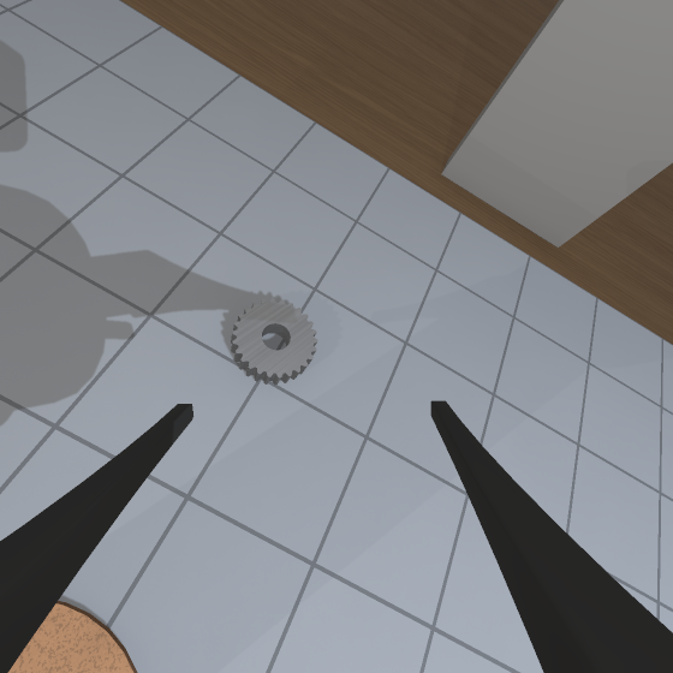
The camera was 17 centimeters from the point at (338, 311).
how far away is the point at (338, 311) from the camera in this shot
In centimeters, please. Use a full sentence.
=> The point at (338, 311) has a depth from the camera of 17 centimeters.
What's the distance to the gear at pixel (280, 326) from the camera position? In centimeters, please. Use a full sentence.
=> The distance from the camera to the gear at pixel (280, 326) is 15 centimeters.
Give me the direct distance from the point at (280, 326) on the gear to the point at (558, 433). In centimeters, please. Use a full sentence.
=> The Euclidean distance from the point at (280, 326) on the gear to the point at (558, 433) measures 13 centimeters.
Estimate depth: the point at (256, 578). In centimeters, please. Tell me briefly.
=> The depth of the point at (256, 578) is 12 centimeters.
